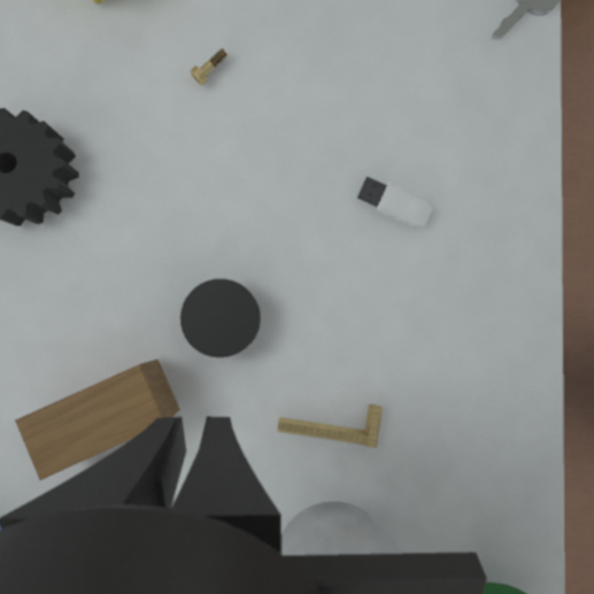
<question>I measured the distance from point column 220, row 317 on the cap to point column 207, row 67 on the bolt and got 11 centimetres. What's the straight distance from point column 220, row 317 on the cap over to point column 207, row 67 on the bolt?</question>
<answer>11 centimetres</answer>
